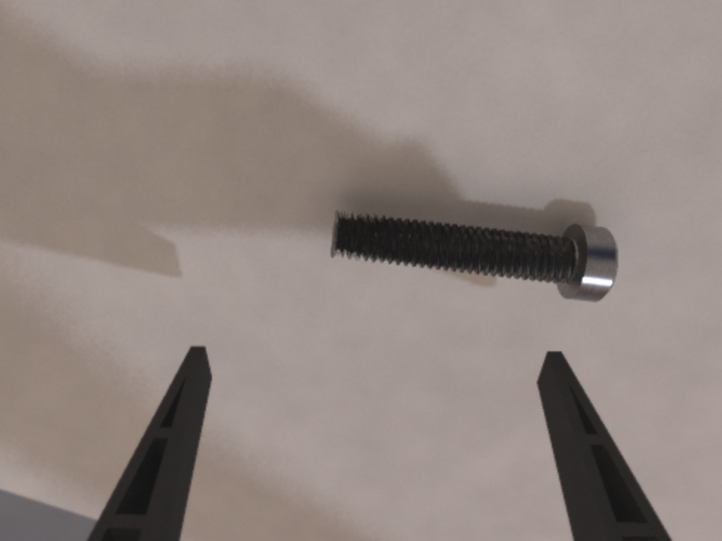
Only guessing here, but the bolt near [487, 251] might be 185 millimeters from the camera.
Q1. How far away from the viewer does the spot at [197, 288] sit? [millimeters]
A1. Depth: 176 millimeters.

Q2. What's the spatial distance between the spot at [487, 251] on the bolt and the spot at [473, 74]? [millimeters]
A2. 41 millimeters

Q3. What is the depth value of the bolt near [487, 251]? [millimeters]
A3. The depth is 148 millimeters.

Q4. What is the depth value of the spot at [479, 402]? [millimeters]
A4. Approximately 209 millimeters.

